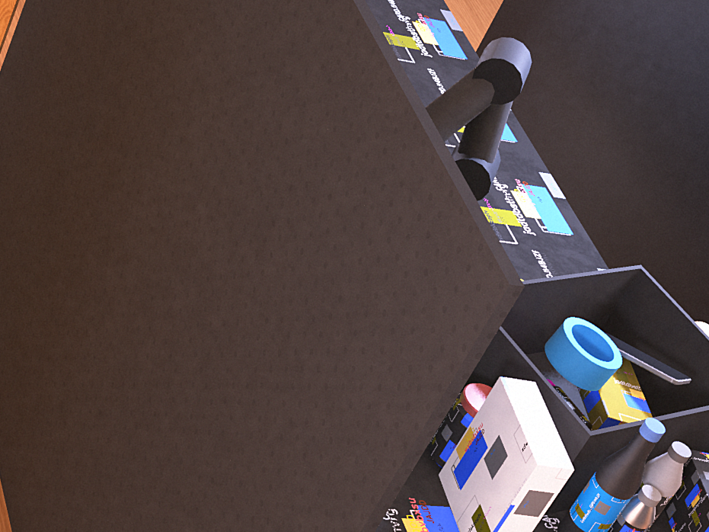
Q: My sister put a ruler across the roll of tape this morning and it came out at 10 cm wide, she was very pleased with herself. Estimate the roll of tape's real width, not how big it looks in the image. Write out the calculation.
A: True size = 10.0 cm (as stated)
No estimate is needed, so the answer is 10.0 cm.
